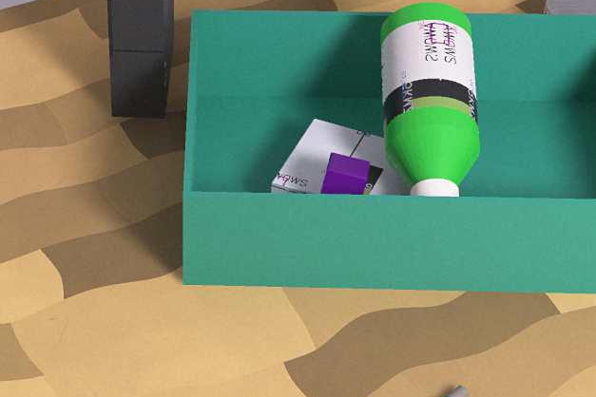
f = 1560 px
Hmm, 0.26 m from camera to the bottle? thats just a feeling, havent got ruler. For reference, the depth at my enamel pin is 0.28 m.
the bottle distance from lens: 0.98 m.
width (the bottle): 0.06 m.
